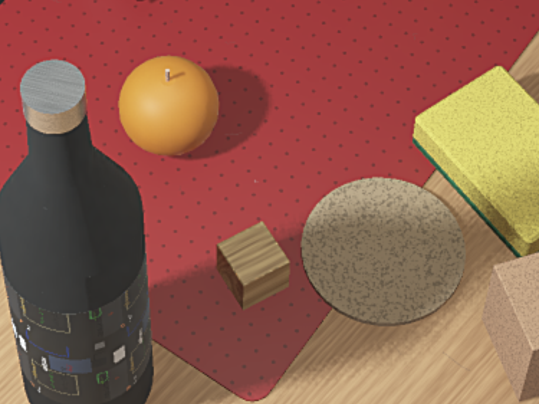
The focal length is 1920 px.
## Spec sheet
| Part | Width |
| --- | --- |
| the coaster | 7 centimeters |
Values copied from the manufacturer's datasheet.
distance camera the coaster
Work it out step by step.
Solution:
Real size ≈ 7.0 cm (as stated)
Edges: (302, 252), (464, 252)
Apparent size = 464 − 302 = 162 px
Distance from the camera = focal length × real size ÷ apparent size = 1920 × 7.0 ÷ 162 = 83.0 cm
